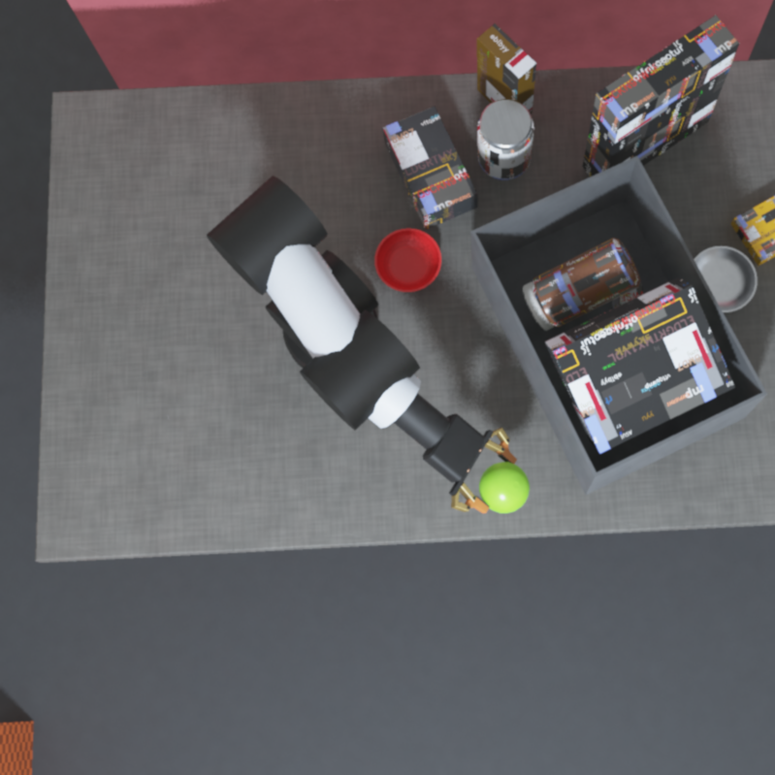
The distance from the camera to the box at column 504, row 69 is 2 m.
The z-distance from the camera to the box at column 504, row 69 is 2 m.
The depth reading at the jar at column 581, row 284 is 1.9 m.
